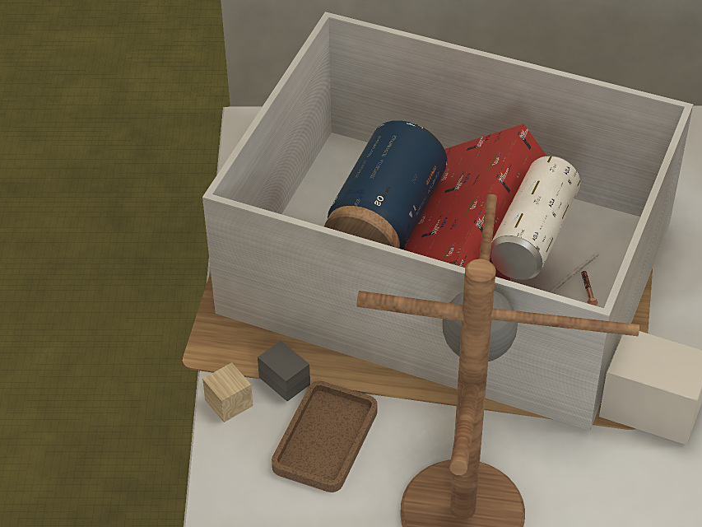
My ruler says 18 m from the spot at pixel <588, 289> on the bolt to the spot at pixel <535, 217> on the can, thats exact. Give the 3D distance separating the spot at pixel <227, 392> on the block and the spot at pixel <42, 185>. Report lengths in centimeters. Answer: 165 centimetres.
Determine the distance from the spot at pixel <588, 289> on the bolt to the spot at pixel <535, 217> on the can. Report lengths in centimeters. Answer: I think there's been a mix-up: it looks like 18 centimetres, not 18 m.
